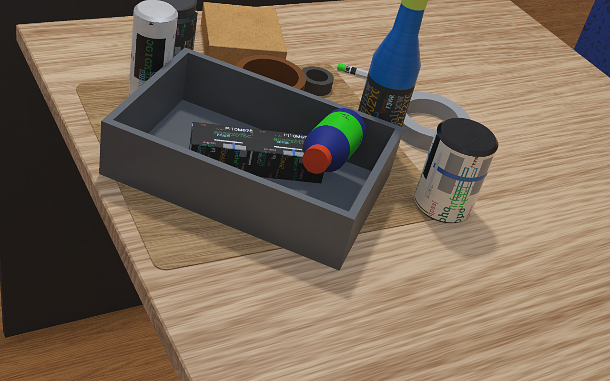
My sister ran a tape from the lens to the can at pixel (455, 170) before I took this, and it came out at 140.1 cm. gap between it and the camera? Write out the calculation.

Distance = 140.1 cm, as given
There's nothing to calculate: the depth is 140.1 cm.
